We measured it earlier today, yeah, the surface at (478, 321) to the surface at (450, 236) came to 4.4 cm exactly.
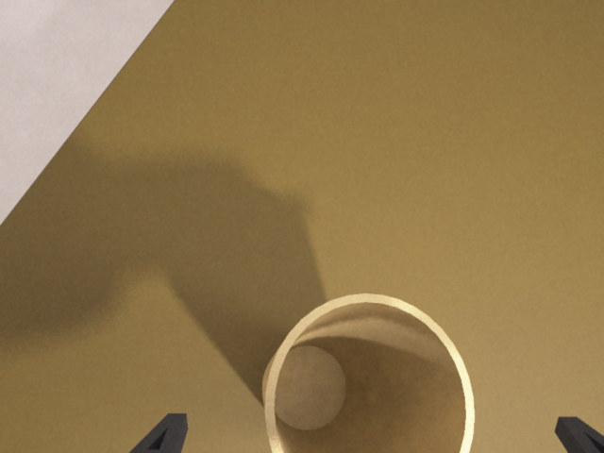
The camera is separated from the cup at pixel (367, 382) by 17.2 cm.
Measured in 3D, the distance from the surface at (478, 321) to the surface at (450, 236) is 4.4 cm.
